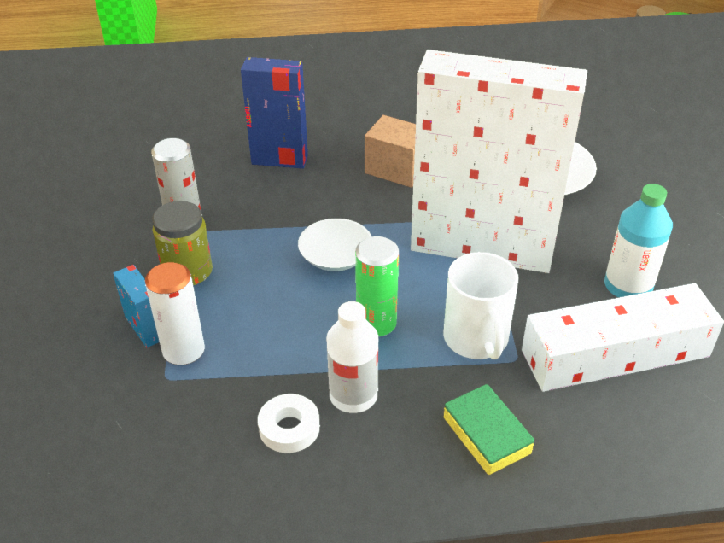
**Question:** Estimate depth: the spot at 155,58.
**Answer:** About 167.3 cm.

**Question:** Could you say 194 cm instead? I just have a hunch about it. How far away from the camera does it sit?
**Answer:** Its depth is about 167.3 cm.

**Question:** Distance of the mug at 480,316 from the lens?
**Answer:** The mug at 480,316 sits about 106.9 cm away.

